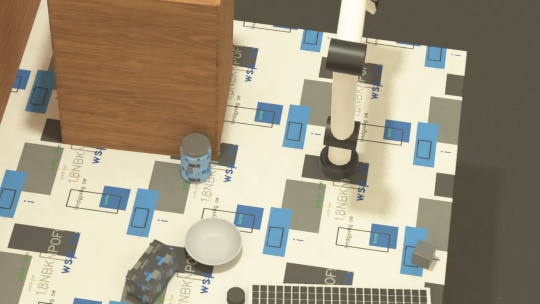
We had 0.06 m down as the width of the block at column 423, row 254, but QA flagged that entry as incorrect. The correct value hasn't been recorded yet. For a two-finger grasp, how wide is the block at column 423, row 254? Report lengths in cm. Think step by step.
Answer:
Distance from the camera ≈ 381.2 cm
Endpoints: (414, 250), (433, 258)
Span in pixels = √((433 − 414)² + (258 − 250)²) = 21 px
Focal length ≈ 1590 px
Physical span = distance from the camera × span in pixels / focal length = 381.2 × 21 / 1590 = 5.0 cm
